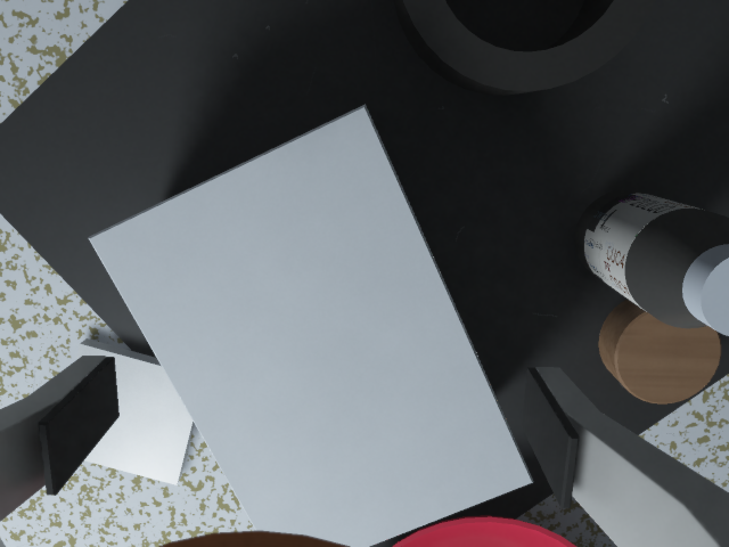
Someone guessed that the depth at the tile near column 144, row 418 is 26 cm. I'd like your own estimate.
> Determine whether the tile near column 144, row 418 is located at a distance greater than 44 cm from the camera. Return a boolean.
false
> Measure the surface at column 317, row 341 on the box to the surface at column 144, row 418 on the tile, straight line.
~14 cm
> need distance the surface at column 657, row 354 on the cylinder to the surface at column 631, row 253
Looks like 8 cm.
